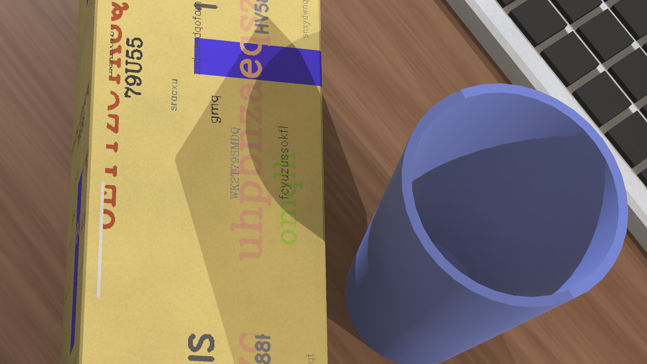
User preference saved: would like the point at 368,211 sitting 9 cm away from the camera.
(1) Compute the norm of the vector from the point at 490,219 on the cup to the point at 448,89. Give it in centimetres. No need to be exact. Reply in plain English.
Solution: A straight line from the point at 490,219 on the cup to the point at 448,89 would be 7 cm long.
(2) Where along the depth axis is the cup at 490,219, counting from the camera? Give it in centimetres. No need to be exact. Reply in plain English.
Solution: In camera coordinates, the cup at 490,219 has a depth of 50 cm.
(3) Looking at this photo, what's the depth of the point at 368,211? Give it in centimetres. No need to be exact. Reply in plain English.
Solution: The point at 368,211 has a depth from the camera of 53 cm.
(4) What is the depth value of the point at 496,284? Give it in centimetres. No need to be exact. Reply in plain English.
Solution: The scene depth at the point at 496,284 is 51 cm.
